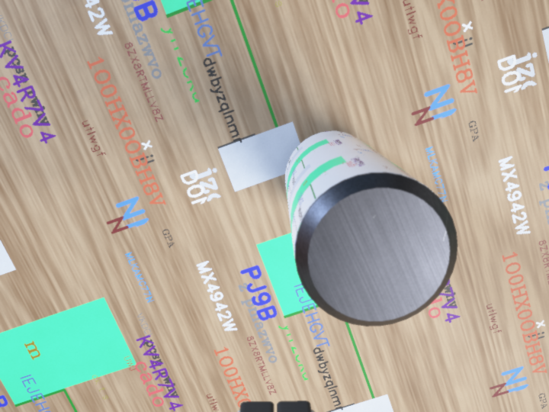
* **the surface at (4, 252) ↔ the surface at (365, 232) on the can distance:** 9.5 in
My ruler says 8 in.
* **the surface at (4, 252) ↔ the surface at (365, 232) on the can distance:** 8 in
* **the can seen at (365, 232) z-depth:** 5.1 in
